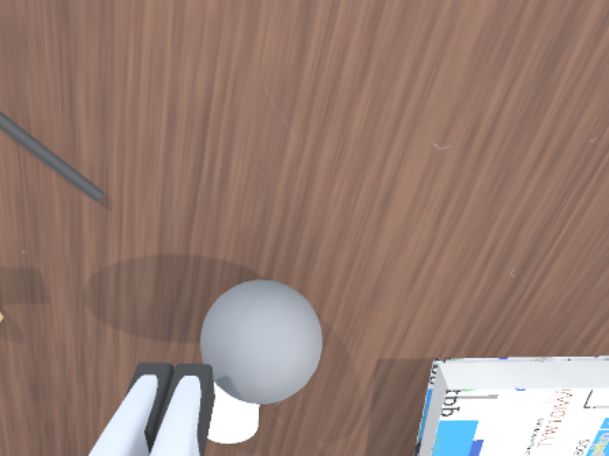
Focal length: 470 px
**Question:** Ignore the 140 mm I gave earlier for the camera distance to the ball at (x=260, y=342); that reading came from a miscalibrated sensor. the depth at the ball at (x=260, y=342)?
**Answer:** Maybe 142 mm.

